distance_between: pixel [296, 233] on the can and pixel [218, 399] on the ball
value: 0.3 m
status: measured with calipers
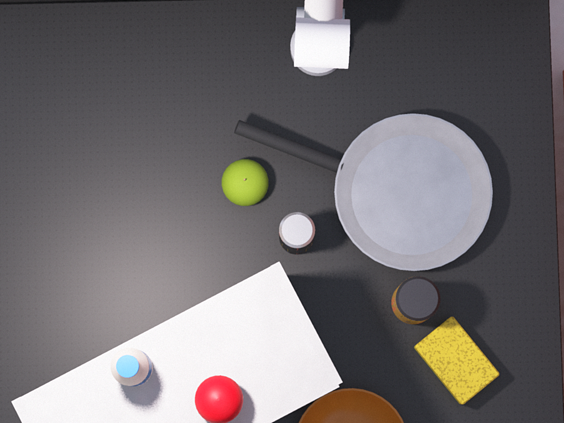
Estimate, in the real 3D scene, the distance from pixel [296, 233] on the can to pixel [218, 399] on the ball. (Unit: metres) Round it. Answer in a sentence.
That's given as 0.3 m.
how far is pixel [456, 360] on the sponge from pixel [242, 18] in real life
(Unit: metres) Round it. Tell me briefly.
0.5 m
